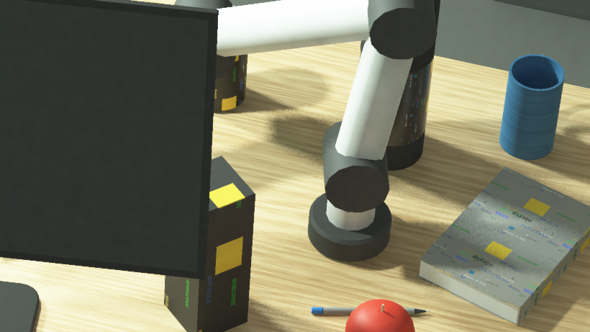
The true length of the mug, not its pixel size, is 0.13 meters.
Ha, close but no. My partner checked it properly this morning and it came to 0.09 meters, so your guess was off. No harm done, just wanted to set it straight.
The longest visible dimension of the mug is 0.09 meters.
